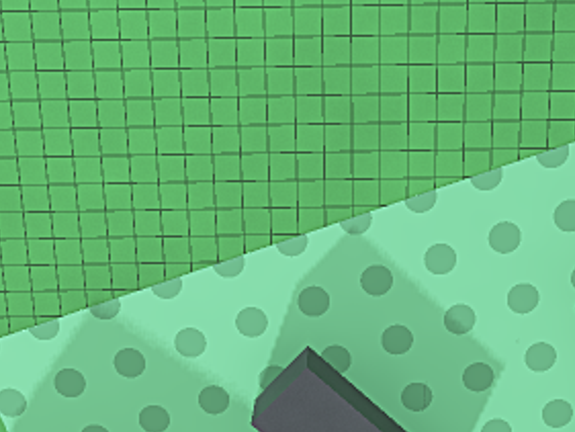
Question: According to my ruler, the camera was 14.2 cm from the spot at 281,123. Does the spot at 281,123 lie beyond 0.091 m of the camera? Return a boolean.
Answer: True

